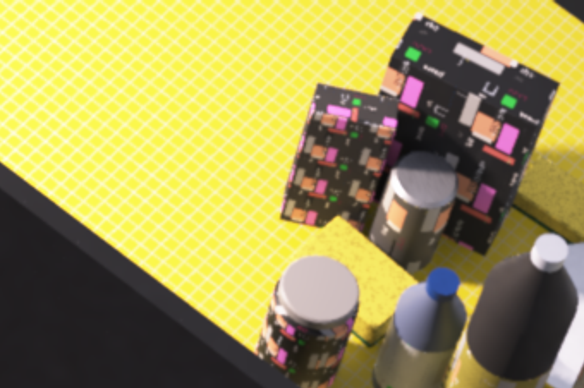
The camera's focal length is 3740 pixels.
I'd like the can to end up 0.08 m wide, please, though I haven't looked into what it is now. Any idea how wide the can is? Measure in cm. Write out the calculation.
Depth ≈ 358.5 cm
Opposite edges: (381, 198), (445, 222)
Size in pixels = √((445 - 381)² + (222 - 198)²) = 68 px
Physical size = depth × size in pixels / focal length = 358.5 × 68 / 3740 = 6.5 cm
